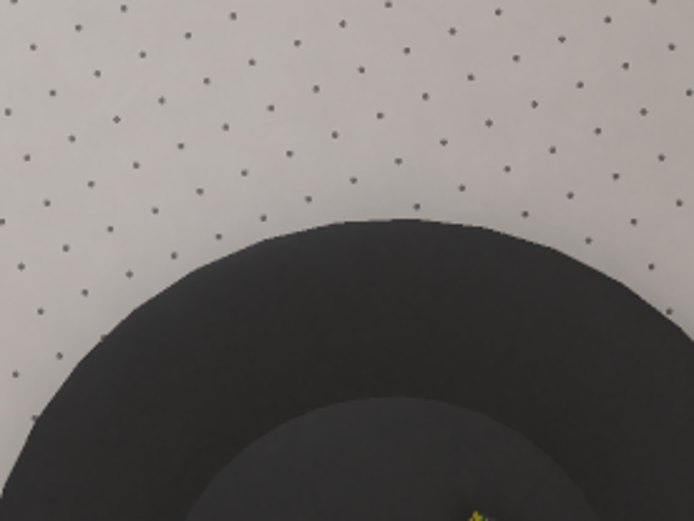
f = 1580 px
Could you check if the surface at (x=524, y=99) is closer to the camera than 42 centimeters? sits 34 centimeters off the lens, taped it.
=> yes
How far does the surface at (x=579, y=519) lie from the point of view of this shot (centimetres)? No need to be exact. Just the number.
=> 34
